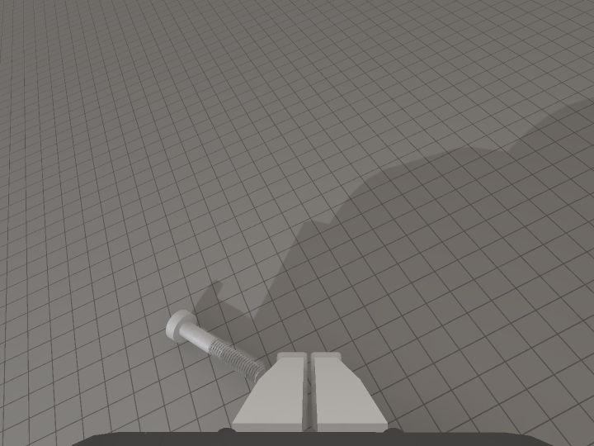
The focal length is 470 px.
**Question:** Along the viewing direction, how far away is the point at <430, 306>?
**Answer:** 16.3 cm

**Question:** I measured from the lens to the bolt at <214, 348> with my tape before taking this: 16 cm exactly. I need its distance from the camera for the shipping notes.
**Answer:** 16 cm

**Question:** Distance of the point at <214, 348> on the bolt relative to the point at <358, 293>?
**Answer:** 5.4 cm

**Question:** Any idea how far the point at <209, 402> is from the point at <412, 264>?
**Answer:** 8.6 cm

